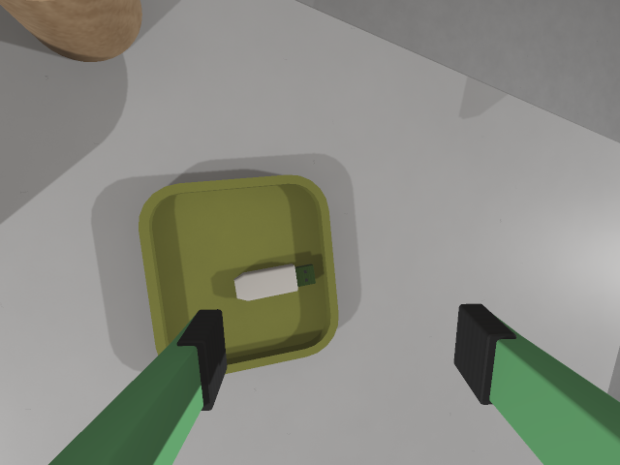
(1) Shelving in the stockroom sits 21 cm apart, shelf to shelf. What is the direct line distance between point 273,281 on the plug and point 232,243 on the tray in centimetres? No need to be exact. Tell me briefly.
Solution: Approximately 3 cm.
